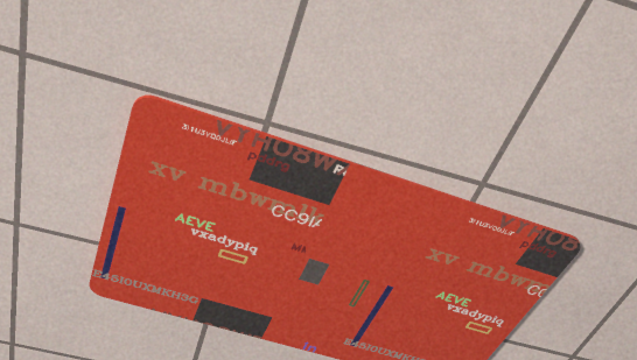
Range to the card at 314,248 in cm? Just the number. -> 14.6
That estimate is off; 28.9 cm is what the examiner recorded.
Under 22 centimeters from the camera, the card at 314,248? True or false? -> false
